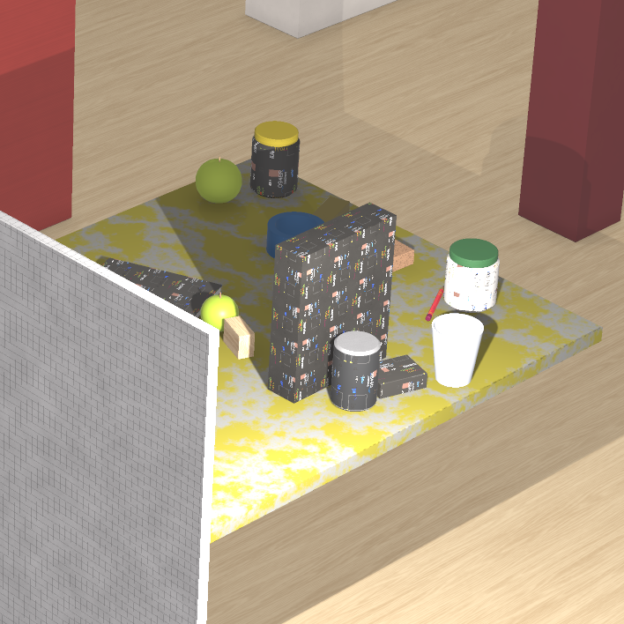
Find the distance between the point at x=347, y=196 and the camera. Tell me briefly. About 7.33 m.
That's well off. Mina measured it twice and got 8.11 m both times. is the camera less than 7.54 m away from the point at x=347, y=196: No
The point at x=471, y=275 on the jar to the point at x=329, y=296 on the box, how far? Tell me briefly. 0.41 m
